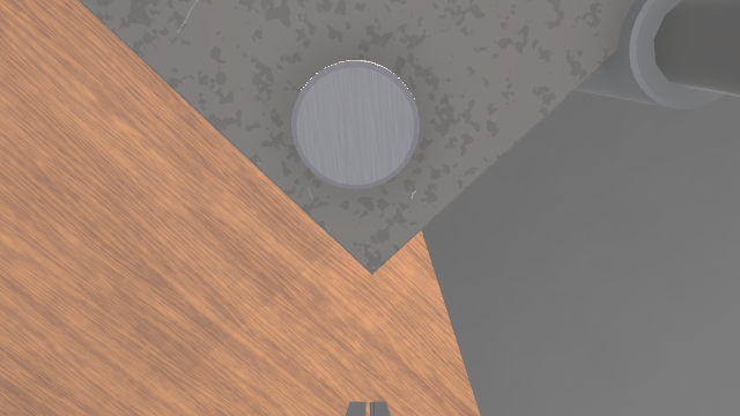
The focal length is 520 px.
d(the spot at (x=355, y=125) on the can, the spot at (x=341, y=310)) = 1.002 meters
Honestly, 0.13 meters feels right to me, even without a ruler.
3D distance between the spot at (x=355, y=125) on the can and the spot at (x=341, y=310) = 1.002 meters
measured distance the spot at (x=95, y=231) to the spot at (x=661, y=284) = 1.212 meters
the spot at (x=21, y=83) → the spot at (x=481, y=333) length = 1.14 meters
